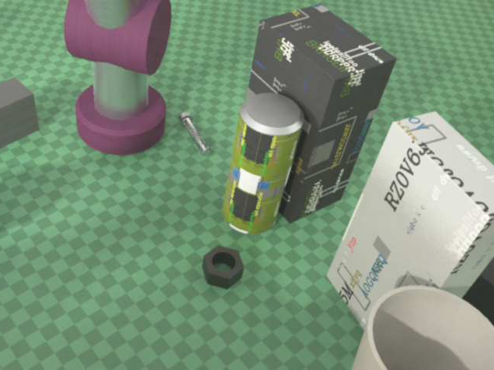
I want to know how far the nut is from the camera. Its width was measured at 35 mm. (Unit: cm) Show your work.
True size ≈ 3.5 cm (as stated)
Opposite edges: (203, 261), (242, 272)
Apparent size = √((242 − 203)² + (272 − 261)²) = 41 px
Focal length ≈ 570 px
Distance = focal length × true size / apparent size = 570 × 3.5 / 41 = 48.7 cm
